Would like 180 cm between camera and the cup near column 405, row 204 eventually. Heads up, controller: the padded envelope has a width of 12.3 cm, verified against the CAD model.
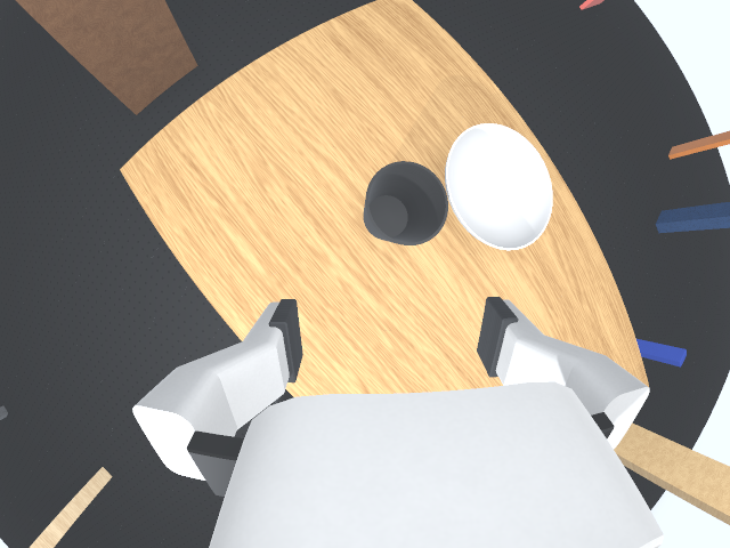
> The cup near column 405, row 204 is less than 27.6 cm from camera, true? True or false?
False
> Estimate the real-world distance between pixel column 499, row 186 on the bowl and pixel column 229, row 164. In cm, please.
37.7 cm
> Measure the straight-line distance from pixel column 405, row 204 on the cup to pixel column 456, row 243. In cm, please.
9 cm
